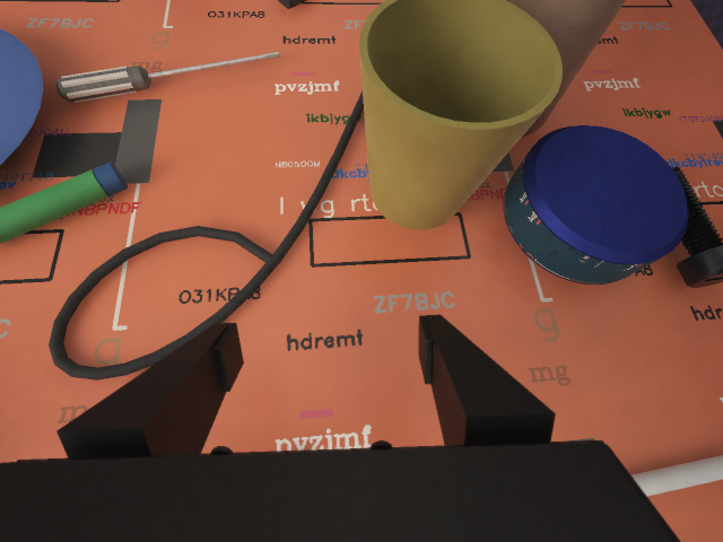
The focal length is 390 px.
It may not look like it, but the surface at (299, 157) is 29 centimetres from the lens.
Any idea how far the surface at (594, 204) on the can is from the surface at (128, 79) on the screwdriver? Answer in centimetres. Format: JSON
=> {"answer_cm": 33.8}
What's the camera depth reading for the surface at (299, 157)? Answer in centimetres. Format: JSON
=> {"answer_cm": 29}
